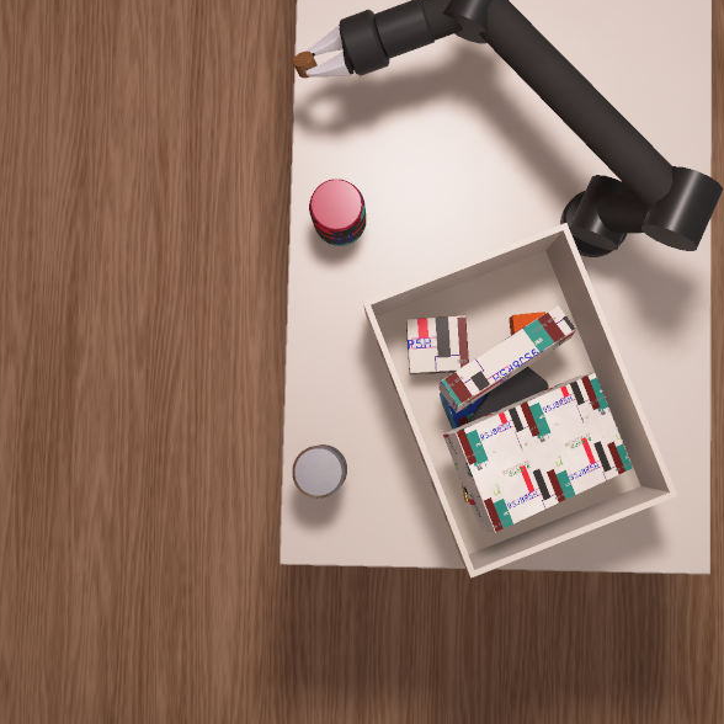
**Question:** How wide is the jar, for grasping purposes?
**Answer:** Somewhere near 8 centimeters.

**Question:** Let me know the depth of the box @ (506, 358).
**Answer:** 149 centimeters or so.

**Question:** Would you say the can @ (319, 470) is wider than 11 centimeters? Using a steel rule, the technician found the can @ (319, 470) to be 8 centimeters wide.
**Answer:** no

